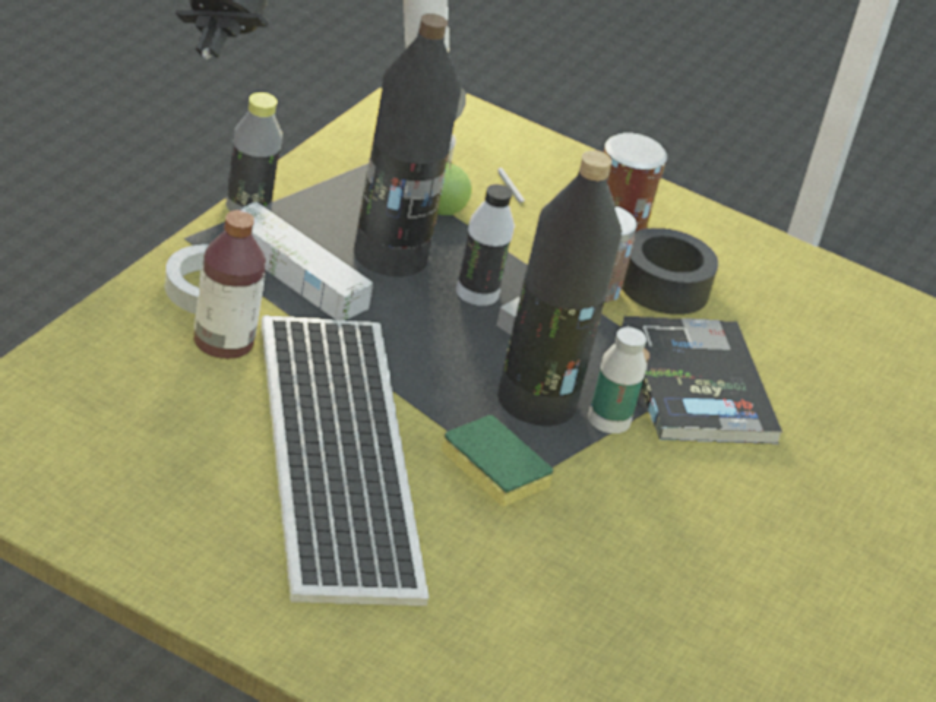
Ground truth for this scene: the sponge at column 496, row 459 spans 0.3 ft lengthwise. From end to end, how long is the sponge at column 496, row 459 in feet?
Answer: 0.3
